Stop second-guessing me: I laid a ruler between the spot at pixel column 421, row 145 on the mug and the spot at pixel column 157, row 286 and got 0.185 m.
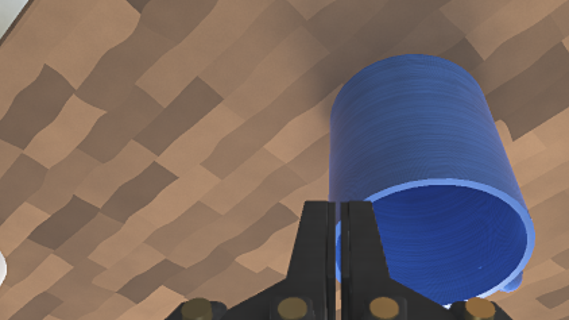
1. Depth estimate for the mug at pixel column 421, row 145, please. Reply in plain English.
The distance between the lens and the mug at pixel column 421, row 145 is 0.141 m.
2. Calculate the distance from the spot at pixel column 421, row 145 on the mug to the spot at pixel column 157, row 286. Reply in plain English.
A string stretched from the spot at pixel column 421, row 145 on the mug to the spot at pixel column 157, row 286 would measure 0.185 m.
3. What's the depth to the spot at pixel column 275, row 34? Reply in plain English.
The camera is separated from the spot at pixel column 275, row 34 by 0.177 m.
